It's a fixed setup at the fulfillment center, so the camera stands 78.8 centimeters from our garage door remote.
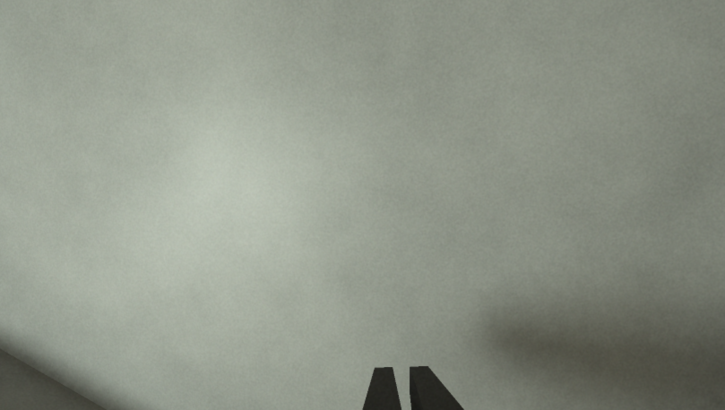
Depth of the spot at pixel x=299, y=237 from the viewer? 16.2 centimeters.
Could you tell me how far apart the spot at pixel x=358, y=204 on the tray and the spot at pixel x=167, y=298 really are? 7.8 centimeters.
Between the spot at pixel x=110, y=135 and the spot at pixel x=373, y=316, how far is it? 10.8 centimeters.
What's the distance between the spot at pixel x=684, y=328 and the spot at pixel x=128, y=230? 17.6 centimeters.
